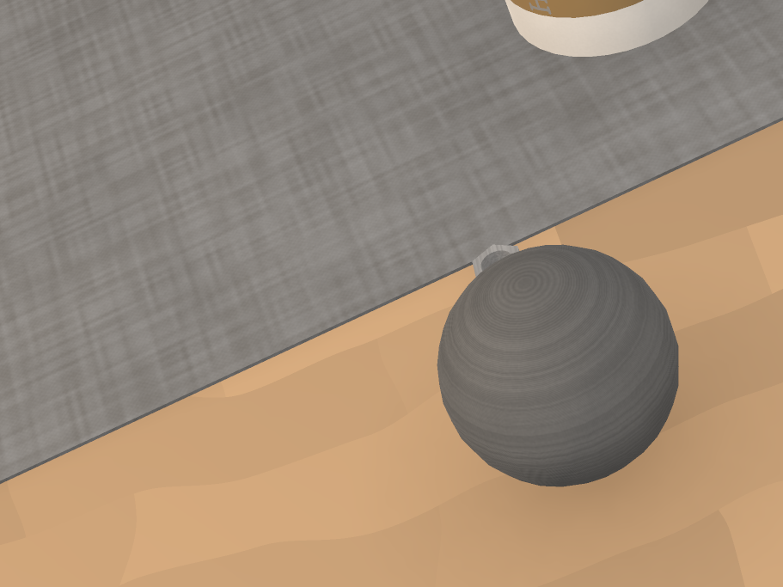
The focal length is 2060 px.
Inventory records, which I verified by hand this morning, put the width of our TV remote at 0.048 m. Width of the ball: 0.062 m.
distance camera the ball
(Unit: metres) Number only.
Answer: 0.513
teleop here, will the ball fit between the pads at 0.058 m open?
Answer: No.
